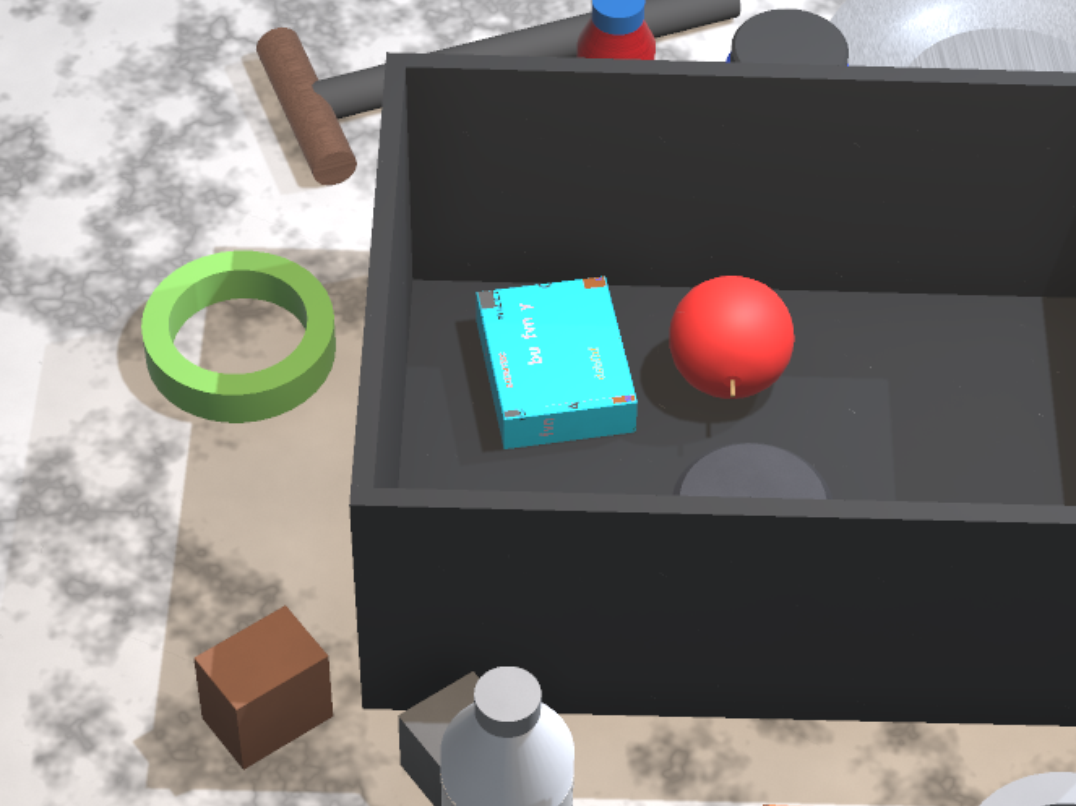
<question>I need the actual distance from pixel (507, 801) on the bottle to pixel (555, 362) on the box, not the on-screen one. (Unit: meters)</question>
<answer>roughly 0.34m</answer>
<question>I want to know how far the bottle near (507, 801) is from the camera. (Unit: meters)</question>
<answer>roughly 1.35m</answer>
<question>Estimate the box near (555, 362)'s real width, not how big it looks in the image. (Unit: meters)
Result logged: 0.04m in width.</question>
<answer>0.04m</answer>
